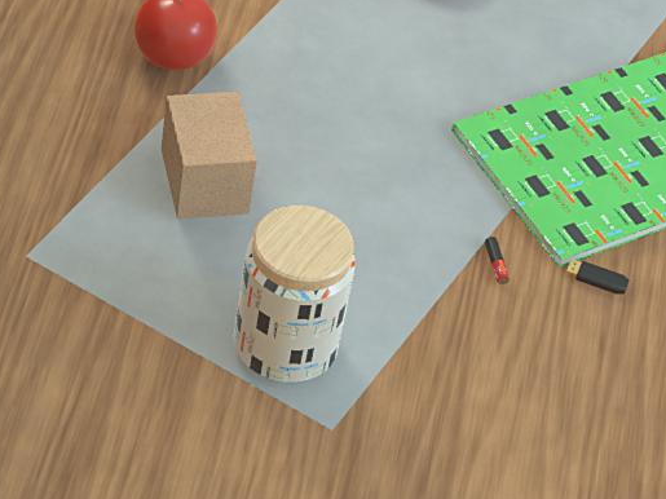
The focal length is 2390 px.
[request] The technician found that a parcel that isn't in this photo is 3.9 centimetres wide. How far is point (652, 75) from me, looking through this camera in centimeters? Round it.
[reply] 212
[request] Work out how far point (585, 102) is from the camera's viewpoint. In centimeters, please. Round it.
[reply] 209
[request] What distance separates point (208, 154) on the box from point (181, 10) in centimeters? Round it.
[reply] 17
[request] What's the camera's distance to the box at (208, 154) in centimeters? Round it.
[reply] 191
